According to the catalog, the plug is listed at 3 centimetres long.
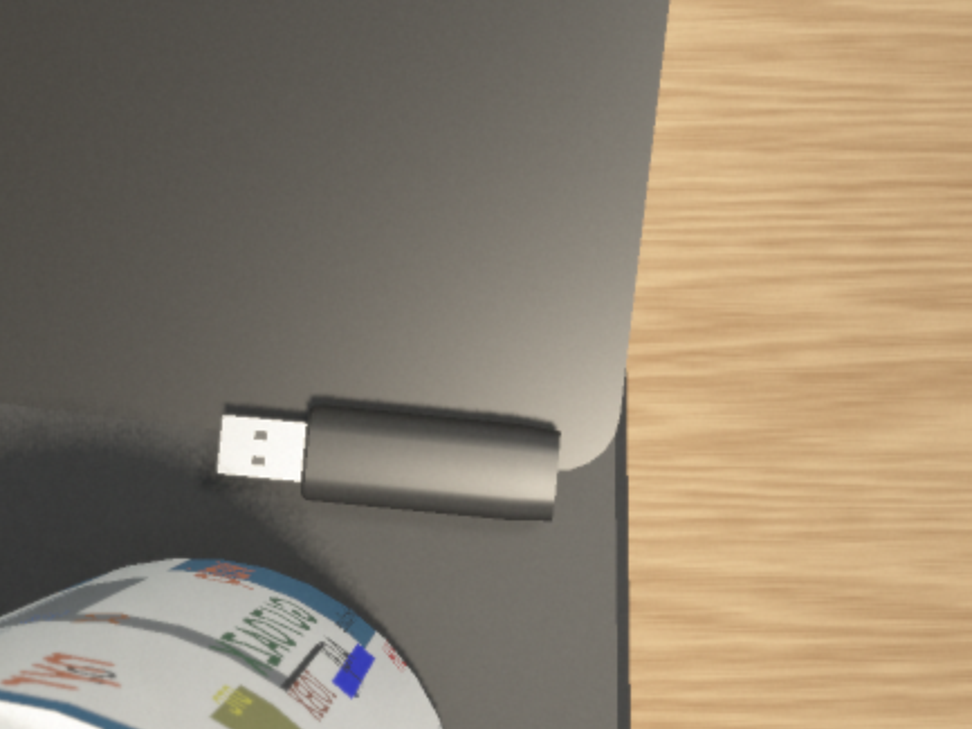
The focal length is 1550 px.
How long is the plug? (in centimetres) 3 centimetres.
